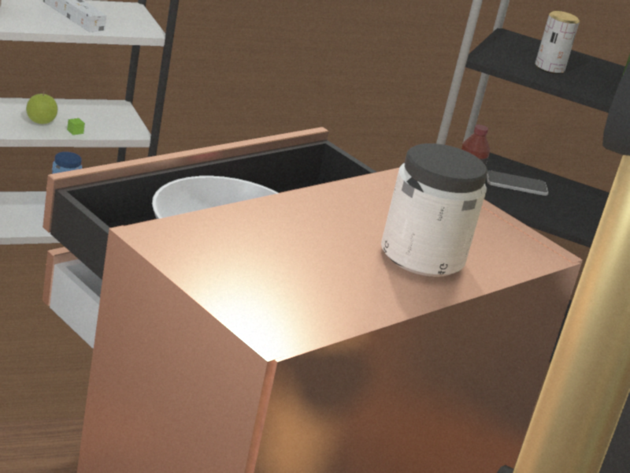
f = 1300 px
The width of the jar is 8.2 cm.
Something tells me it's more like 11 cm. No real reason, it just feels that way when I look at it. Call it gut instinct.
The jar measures 8.2 cm across.
